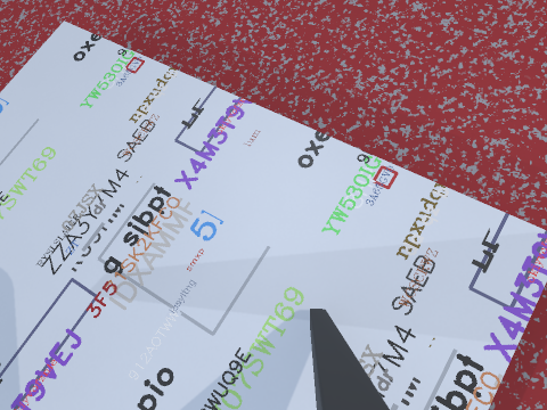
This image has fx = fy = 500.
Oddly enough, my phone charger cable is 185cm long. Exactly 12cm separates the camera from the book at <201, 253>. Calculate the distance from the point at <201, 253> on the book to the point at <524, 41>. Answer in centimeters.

Roughly 10.8cm.

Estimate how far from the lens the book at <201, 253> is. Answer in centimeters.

12cm.

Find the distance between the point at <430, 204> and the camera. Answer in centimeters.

Roughly 11.3cm.

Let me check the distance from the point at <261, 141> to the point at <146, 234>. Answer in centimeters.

Roughly 3.7cm.

